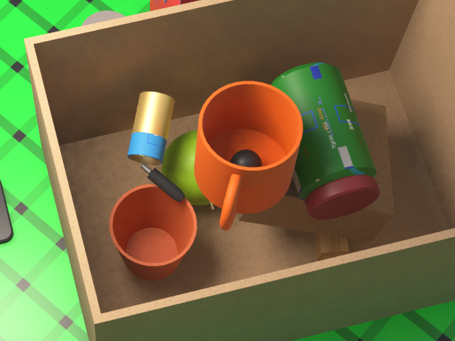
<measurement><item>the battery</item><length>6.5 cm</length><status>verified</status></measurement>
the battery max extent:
6.5 cm
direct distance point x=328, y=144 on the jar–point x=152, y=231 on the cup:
22.4 cm
